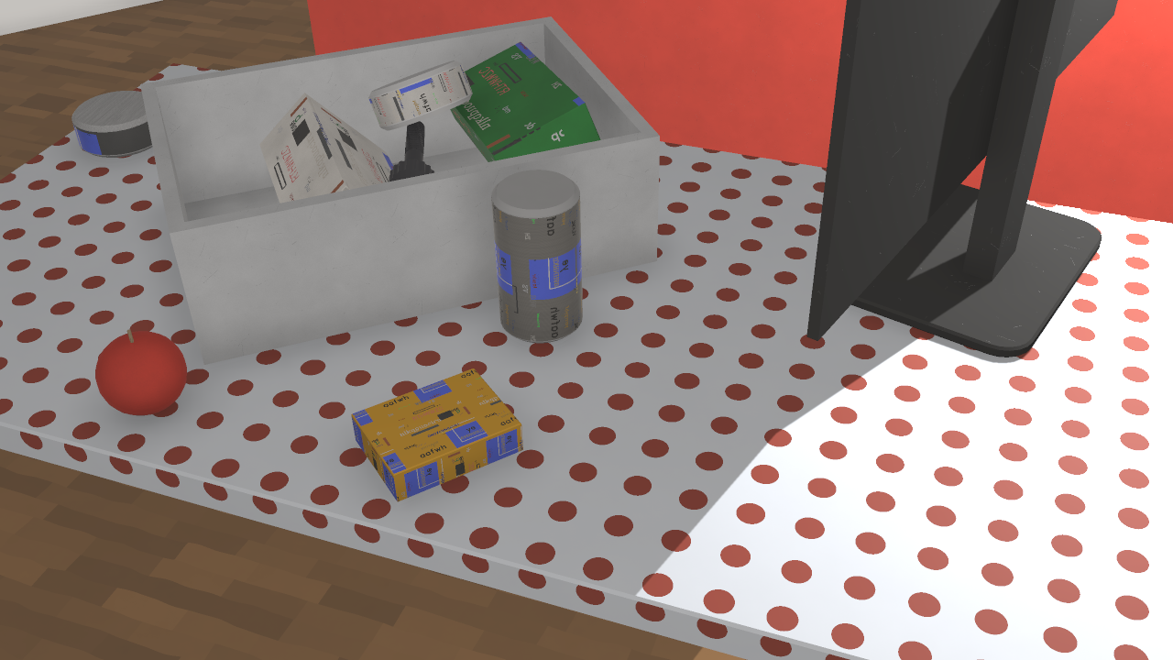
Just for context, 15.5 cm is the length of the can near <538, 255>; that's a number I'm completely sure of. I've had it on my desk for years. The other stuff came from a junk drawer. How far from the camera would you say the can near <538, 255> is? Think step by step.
Physical size = 15.5 cm (as stated)
Opposite edges: (534, 169), (541, 342)
Apparent size = sqrt((541 - 534)**2 + (342 - 169)**2) = 173 px
Focal length ~ 1210 px
Distance = focal length * physical size / apparent size = 1210 * 15.5 / 173 = 108.4 cm
